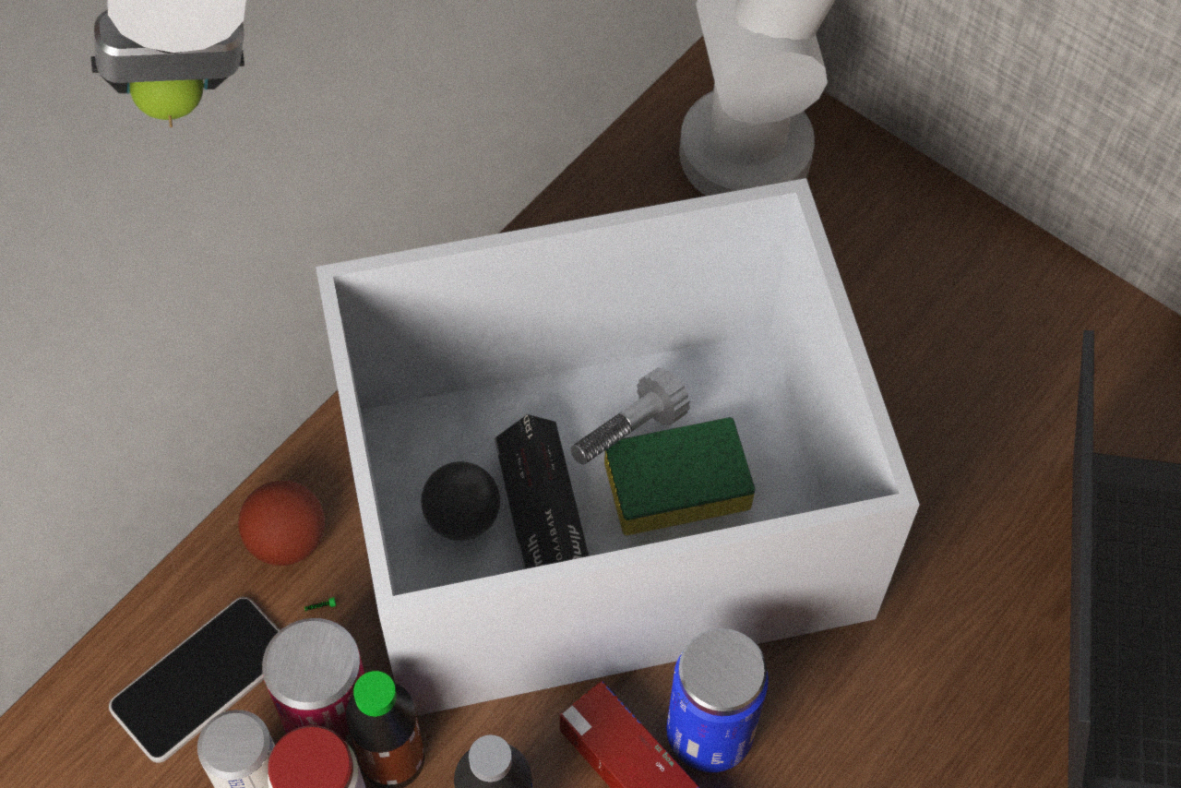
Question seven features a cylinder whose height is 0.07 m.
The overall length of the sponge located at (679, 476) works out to 0.12 m.
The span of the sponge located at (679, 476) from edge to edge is 0.08 m.
